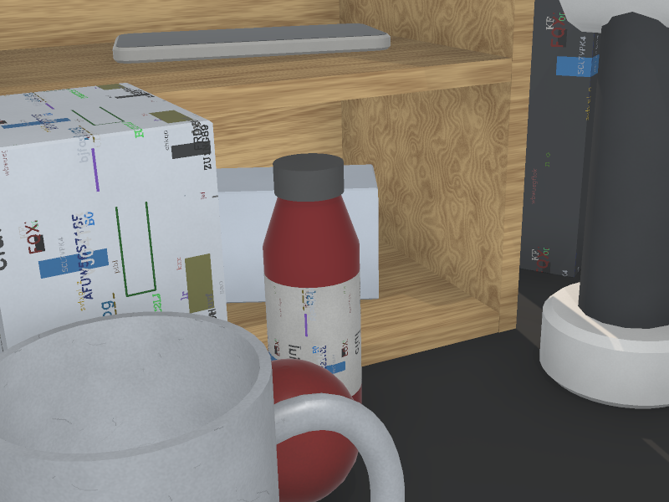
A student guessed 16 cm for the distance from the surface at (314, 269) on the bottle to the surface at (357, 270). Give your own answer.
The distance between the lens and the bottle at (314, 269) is 35.3 cm.
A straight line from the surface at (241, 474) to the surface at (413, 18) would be 36.1 cm long.
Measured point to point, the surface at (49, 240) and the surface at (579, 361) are 25.8 cm apart.
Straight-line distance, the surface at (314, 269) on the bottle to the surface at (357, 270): 2.4 cm.
